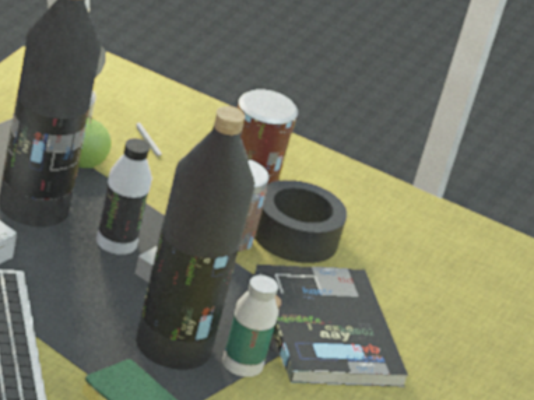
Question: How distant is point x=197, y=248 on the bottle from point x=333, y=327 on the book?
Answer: 0.9 ft

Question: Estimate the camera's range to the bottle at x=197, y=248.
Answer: 7.3 ft

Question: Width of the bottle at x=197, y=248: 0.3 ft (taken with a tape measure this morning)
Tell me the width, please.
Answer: 0.3 ft

